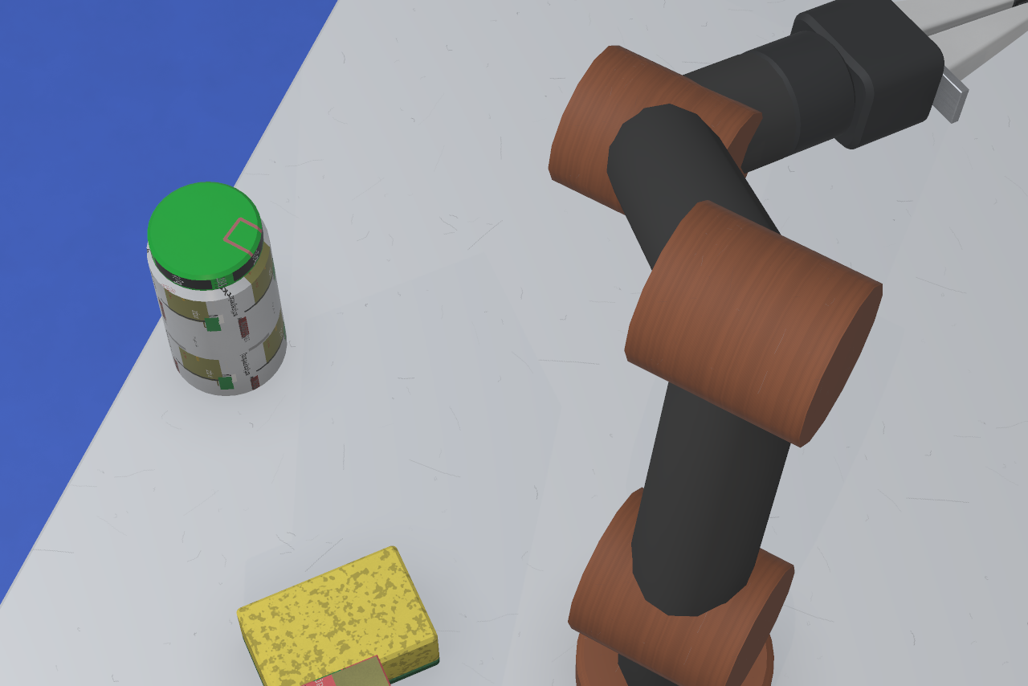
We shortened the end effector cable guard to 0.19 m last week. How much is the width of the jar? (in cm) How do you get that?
Depth ≈ 146.5 cm
Opposite edges: (158, 303), (275, 274)
Size in pixels = √((275 - 158)² + (303 - 274)²) = 121 px
Focal length ≈ 2740 px
Real size = depth · size in pixels / focal length = 146.5 · 121 / 2740 = 6.5 cm
